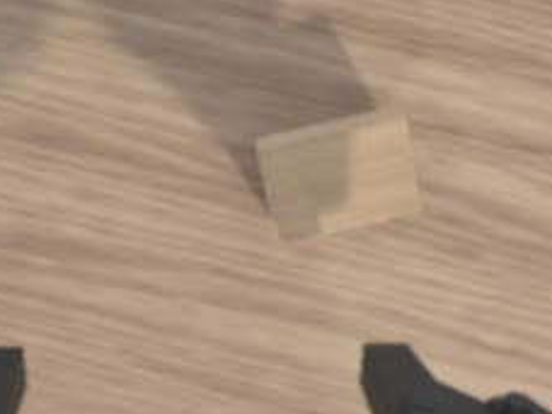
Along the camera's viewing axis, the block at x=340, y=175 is 16.7 cm out.
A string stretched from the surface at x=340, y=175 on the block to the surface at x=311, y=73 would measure 3.5 cm.
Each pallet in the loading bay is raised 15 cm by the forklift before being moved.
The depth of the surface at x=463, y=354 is 20.5 cm.
